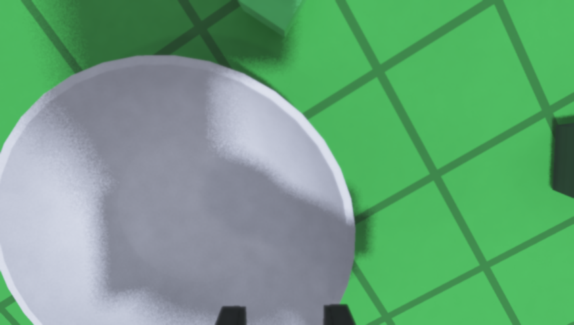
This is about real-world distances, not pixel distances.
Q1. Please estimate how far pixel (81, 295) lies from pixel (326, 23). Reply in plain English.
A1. I get 16.7 cm.

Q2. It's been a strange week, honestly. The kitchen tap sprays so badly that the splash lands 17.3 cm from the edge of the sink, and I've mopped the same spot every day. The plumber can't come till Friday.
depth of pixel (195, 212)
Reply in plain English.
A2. It's about 16.8 cm away.

